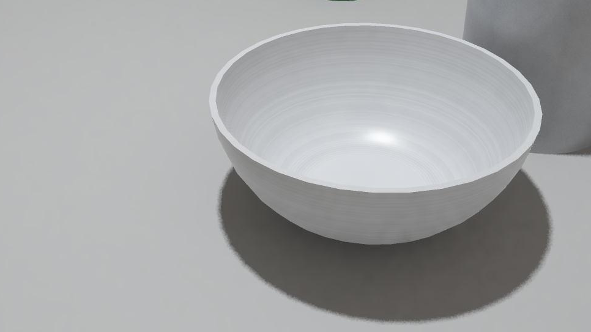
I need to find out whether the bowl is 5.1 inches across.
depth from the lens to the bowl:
16.2 inches
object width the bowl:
5.2 inches
